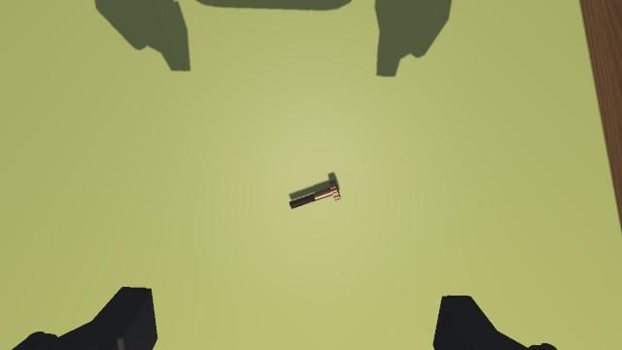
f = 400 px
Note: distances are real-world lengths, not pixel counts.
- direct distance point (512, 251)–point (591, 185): 7 centimetres
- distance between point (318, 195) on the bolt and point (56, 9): 20 centimetres
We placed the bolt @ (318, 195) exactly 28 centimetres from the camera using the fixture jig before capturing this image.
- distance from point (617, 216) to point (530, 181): 8 centimetres
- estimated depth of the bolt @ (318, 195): 28 centimetres
